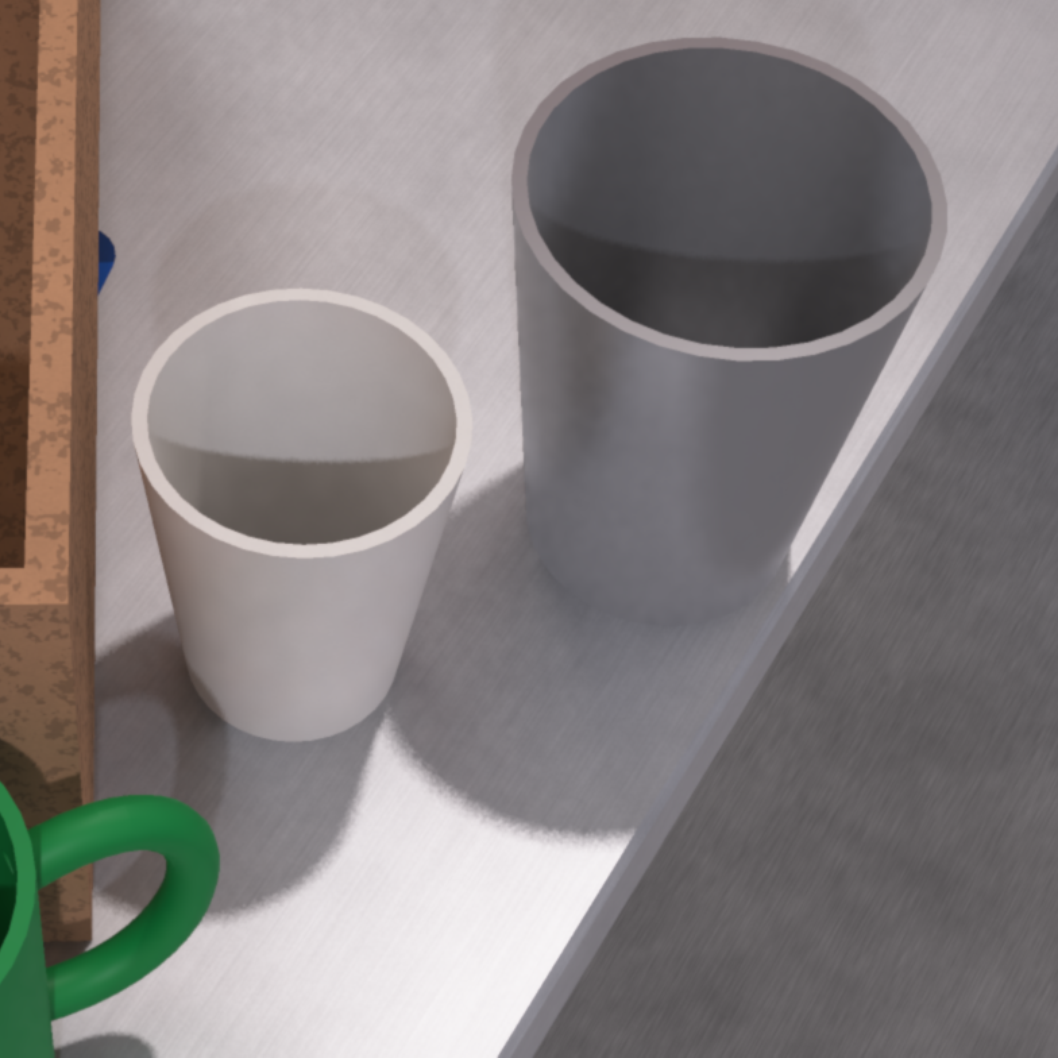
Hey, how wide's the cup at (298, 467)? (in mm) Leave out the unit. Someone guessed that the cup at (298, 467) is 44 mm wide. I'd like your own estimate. 60
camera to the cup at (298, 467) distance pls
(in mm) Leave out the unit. 590
